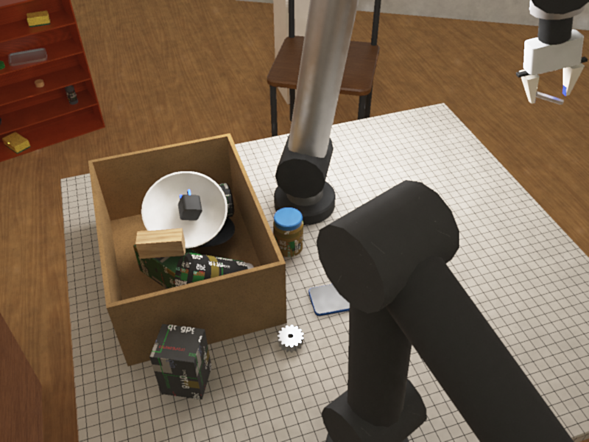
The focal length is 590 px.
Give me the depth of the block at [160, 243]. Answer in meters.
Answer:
1.073 m.
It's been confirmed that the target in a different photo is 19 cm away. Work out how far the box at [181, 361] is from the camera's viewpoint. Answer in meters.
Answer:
0.935 m.
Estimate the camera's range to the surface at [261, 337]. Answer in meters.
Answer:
1.103 m.
